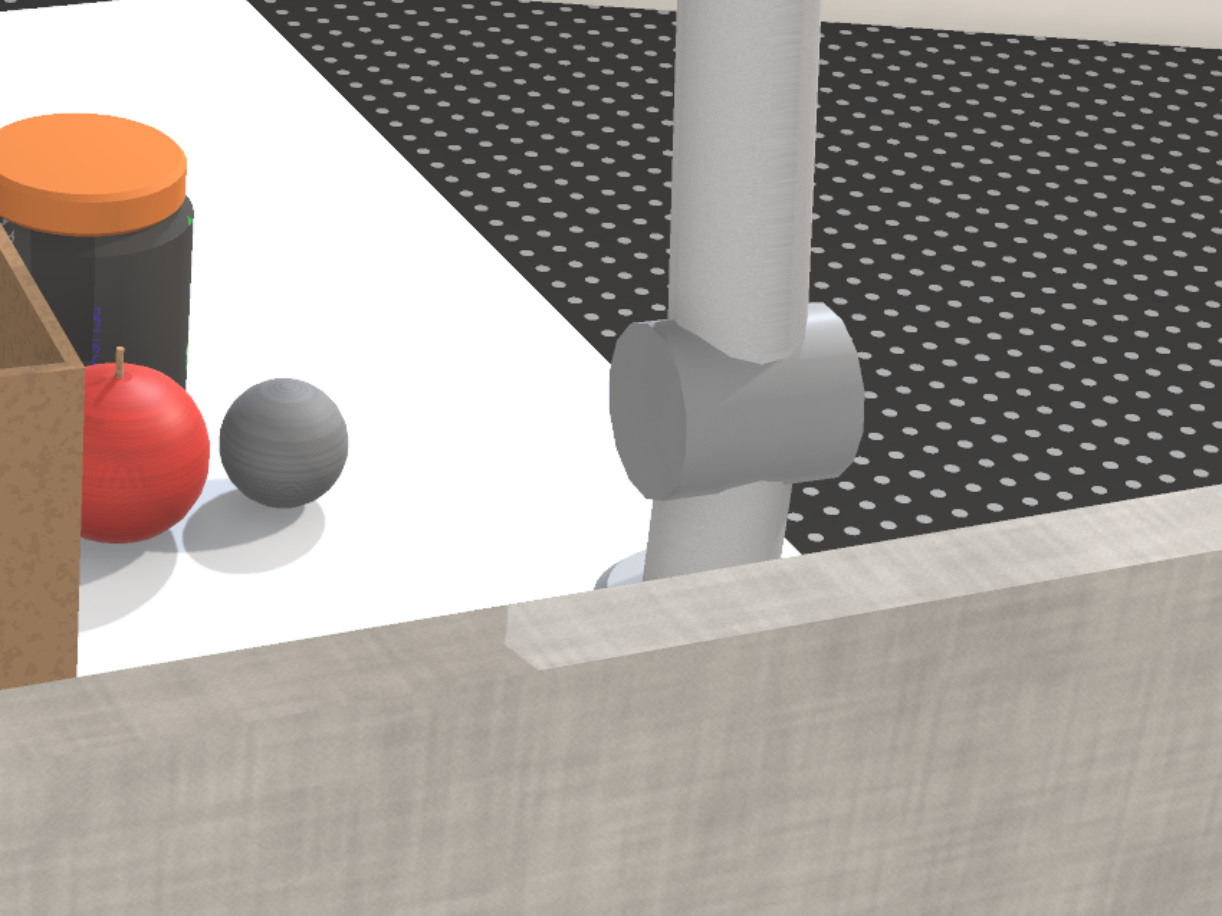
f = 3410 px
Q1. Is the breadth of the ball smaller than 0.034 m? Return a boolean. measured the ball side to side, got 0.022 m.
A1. true

